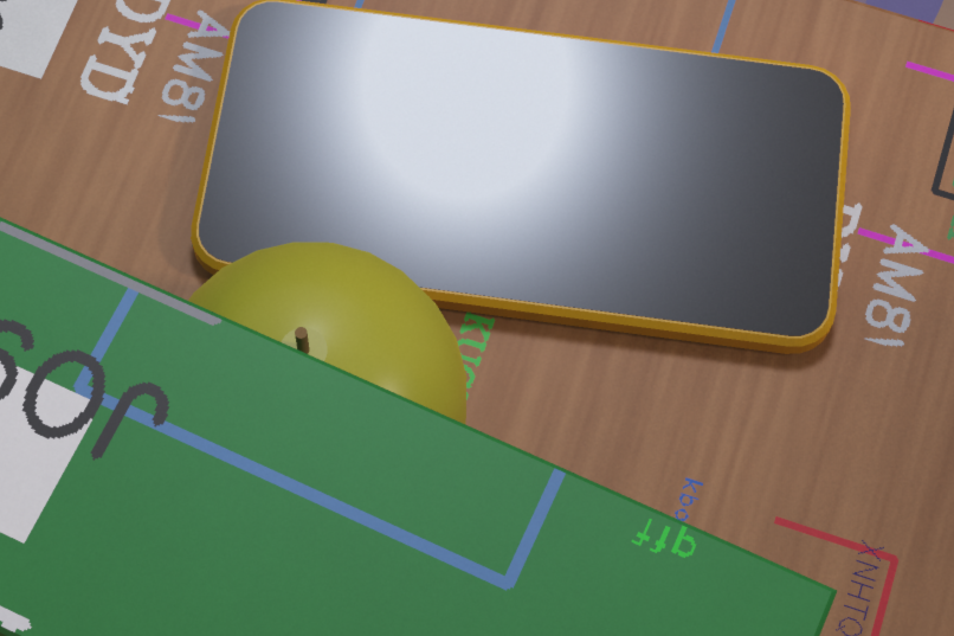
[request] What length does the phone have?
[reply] ~6 in
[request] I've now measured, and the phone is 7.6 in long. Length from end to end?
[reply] 7.6 in
